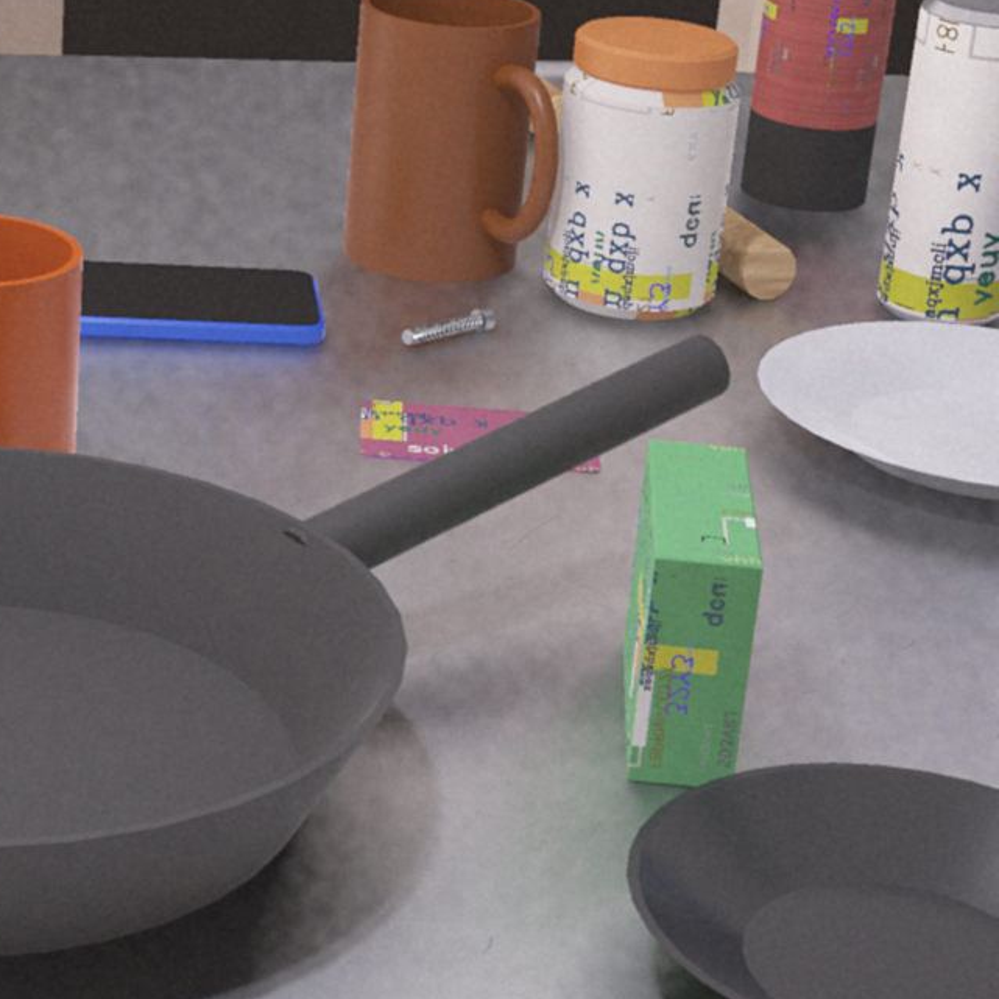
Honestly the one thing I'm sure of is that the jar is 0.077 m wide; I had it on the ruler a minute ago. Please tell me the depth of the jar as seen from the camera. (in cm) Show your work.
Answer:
Physical size: about 7.7 cm (given)
Edge pixels: (560, 158), (727, 179)
Apparent size = sqrt((727 - 560)^2 + (179 - 158)^2) = 168 px
Focal length: about 2810 px
Depth = focal length * physical size / apparent size = 2810 * 7.7 / 168 = 128.8 cm
